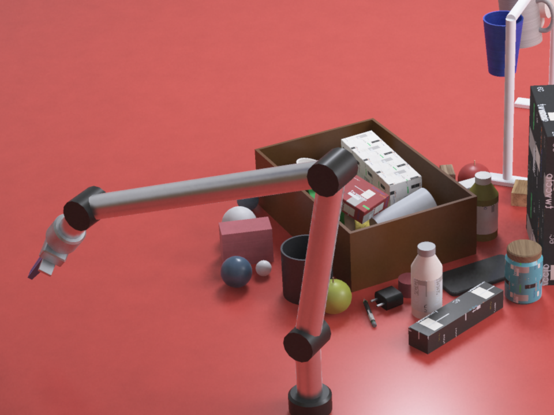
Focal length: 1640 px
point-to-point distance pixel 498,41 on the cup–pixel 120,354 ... 0.94 meters
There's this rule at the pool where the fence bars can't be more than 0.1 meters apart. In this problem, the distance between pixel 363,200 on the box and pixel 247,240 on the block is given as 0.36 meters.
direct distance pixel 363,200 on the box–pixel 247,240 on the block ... 0.36 meters
